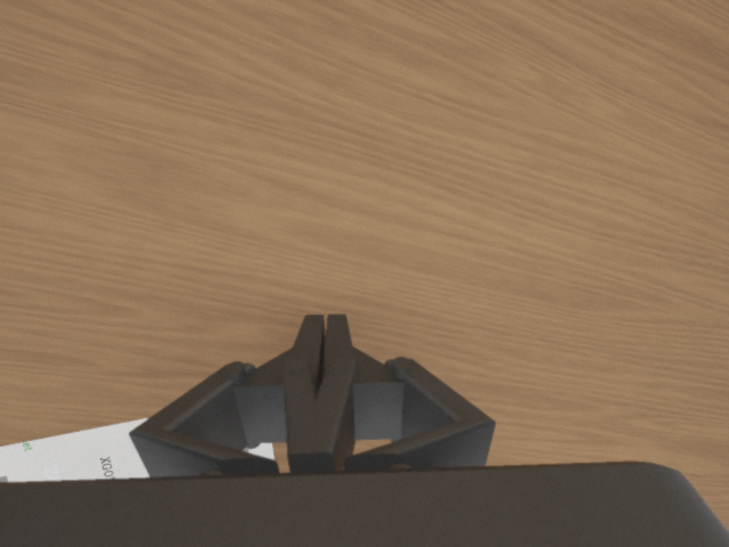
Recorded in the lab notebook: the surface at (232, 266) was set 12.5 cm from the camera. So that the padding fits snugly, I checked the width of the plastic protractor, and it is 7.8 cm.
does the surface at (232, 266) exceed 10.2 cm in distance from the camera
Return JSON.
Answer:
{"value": true}
